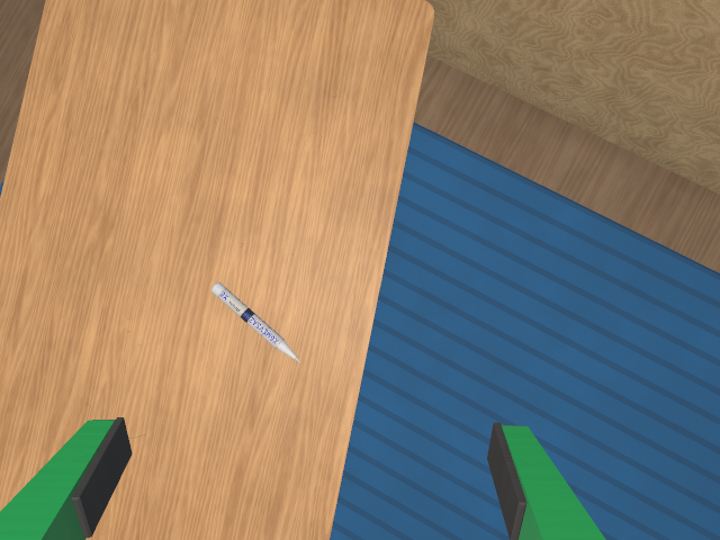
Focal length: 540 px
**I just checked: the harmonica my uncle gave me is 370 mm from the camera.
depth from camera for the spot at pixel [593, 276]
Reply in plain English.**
Approximately 390 mm.

